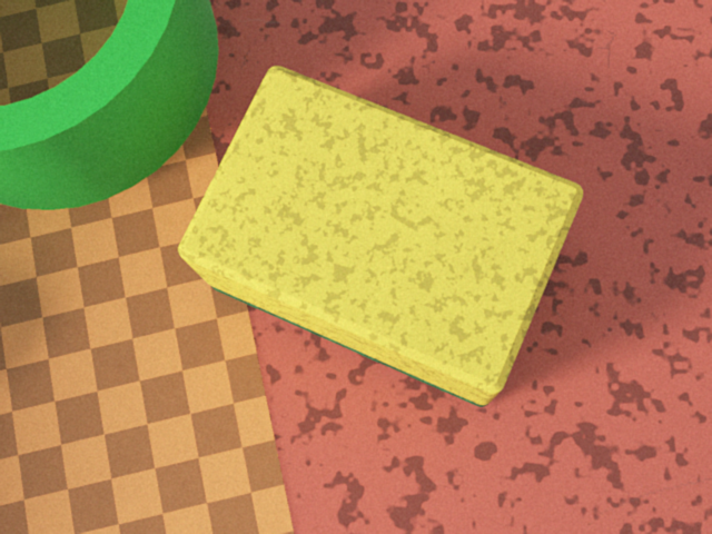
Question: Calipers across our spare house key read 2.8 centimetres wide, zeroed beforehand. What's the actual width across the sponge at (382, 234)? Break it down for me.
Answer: Depth: about 22.3 cm
Edge pixels: (220, 163), (538, 300)
Apparent size = sqrt((538 - 220)^2 + (300 - 163)^2) = 346 px
Focal length: about 900 px
Real size = depth * apparent size / focal length = 22.3 * 346 / 900 = 8.6 cm
